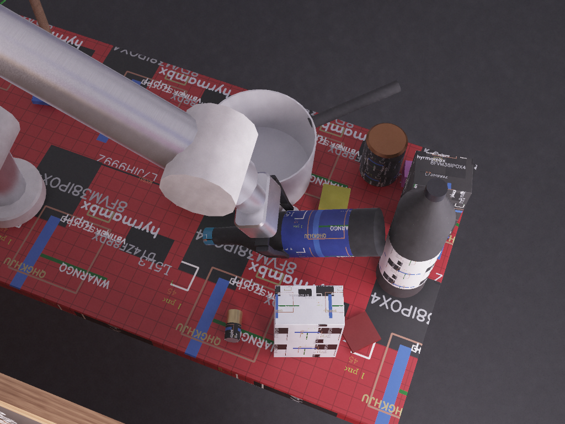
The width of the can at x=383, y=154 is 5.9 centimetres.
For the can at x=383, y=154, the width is 5.9 centimetres.
